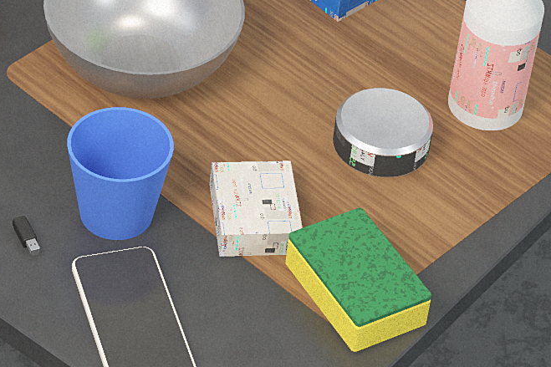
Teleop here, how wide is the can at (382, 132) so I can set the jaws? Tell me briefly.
The can at (382, 132) has a width of 0.08m.
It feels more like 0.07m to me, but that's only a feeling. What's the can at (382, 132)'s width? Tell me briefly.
The width across the can at (382, 132) works out to 0.08m.
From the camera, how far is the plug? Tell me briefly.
The range from the camera to the plug is 1.96m.
